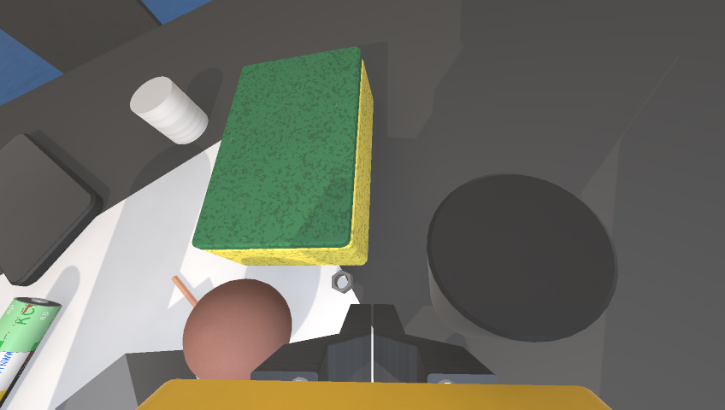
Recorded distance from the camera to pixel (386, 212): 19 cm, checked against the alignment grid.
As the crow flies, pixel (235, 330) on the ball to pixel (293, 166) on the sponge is 8.6 cm.
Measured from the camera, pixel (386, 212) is 19 cm away.
